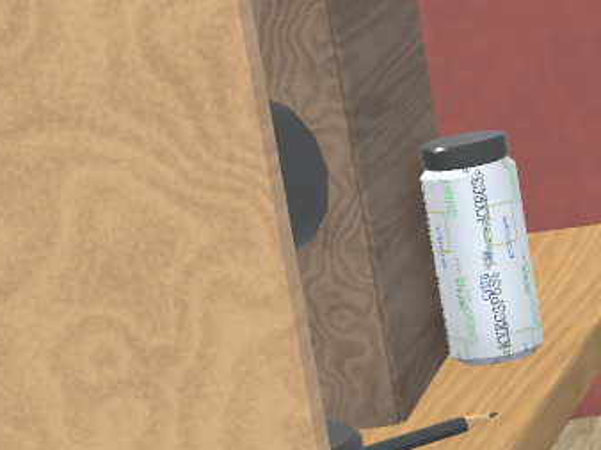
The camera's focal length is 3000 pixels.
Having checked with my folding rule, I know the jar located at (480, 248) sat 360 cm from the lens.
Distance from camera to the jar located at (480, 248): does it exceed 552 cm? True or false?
false
